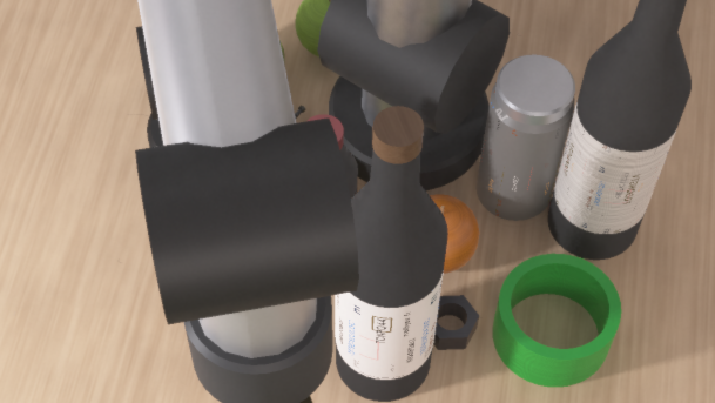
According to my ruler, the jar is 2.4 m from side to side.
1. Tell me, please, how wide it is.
2.4 m can't be right. It looks like about 2.4 inches.
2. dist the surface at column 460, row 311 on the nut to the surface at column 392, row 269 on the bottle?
8.1 inches
